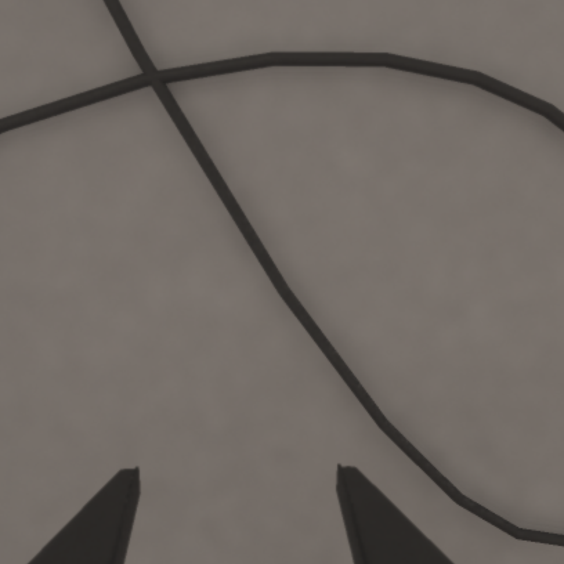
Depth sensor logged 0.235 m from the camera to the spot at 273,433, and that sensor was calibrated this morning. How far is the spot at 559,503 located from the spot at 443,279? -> Around 0.112 m
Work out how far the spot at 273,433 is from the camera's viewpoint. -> 0.235 m
